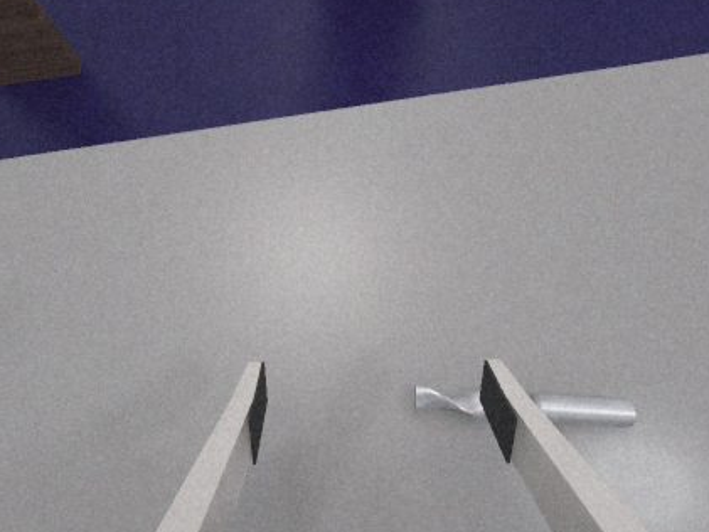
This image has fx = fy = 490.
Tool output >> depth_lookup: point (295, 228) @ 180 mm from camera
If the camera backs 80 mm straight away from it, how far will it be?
260 mm
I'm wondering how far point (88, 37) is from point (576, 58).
Roughly 1161 mm
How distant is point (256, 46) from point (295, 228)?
Roughly 1123 mm
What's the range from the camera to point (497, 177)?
Roughly 189 mm
